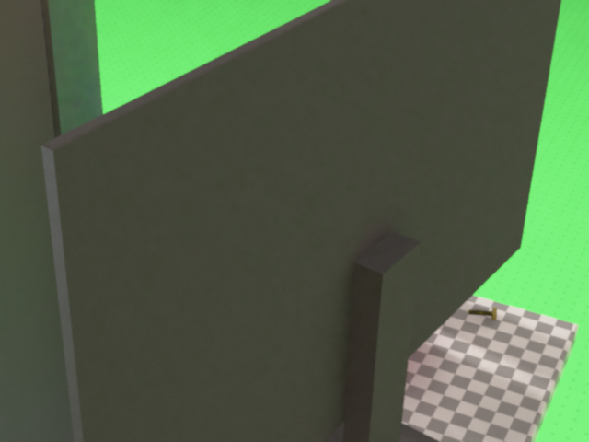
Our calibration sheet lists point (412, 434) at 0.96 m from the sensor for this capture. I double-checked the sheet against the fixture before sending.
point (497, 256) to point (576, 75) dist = 2.298 m.
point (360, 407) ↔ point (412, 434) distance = 0.169 m.
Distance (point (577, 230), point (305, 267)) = 1.866 m.
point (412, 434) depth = 0.96 m.
